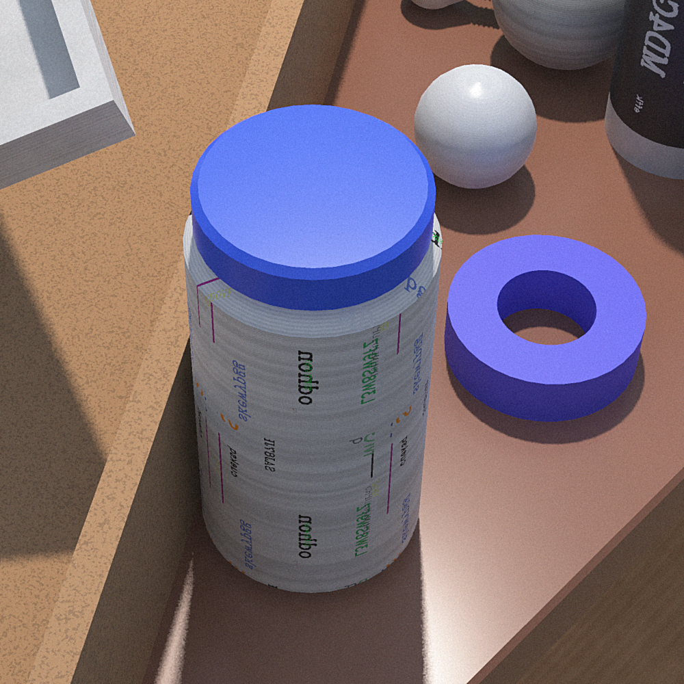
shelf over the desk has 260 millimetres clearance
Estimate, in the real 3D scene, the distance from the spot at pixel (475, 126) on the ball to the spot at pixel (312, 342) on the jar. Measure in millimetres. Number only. 192
